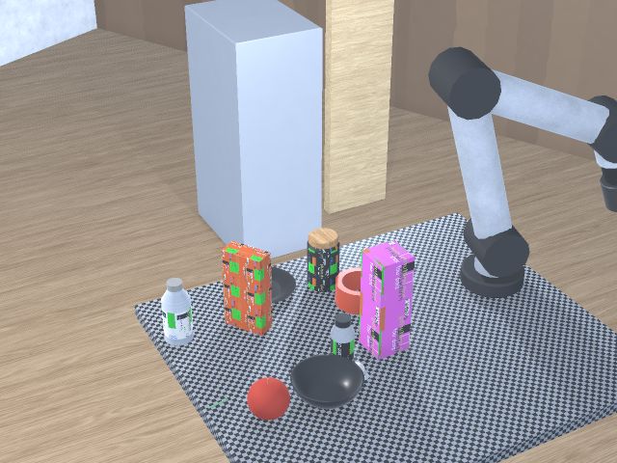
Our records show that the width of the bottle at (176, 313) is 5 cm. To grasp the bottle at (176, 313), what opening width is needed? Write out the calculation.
Actual size = 5.0 cm (your figure)
There's nothing to calculate: the width is 5.0 cm.
